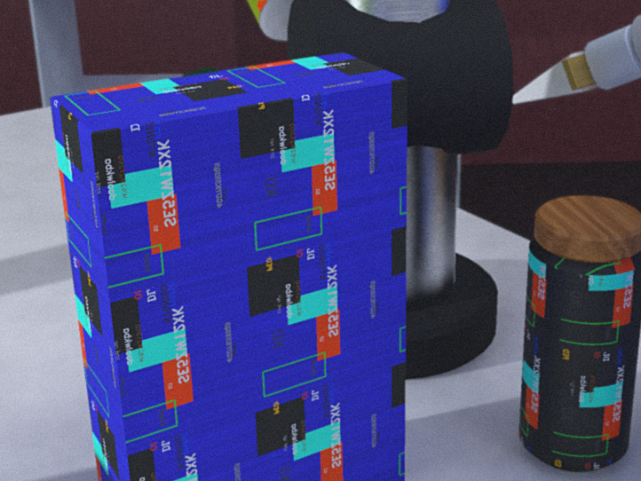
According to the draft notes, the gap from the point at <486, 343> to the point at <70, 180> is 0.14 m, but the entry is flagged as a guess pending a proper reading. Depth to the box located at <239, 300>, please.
The depth of the box located at <239, 300> is 0.47 m.
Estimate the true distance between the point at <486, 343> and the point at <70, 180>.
Measured point to point, the point at <486, 343> and the point at <70, 180> are 0.33 m apart.
